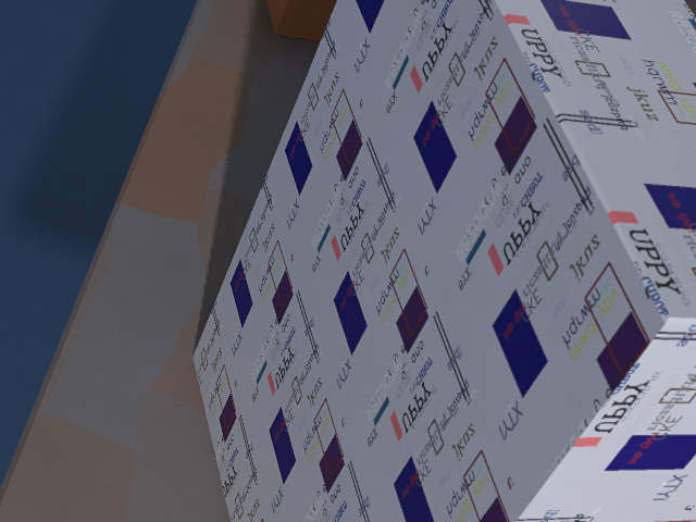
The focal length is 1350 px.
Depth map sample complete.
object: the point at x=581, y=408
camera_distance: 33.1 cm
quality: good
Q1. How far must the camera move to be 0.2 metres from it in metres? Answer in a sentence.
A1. That would be 0.131 metres.

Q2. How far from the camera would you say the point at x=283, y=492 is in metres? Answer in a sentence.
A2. It's 0.504 metres away.

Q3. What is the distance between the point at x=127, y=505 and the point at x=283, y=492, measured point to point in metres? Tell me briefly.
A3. Straight line: 0.078 metres.

